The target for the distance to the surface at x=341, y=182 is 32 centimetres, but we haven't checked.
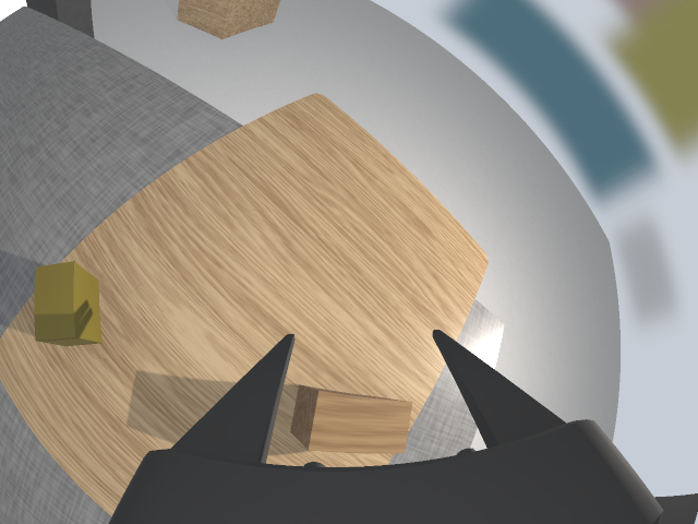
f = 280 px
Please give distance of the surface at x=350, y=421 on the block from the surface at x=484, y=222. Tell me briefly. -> It comes to 192.4 centimetres.
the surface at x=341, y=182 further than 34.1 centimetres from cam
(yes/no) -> no
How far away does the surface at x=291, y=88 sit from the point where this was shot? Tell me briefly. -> 145.6 centimetres, roughly.
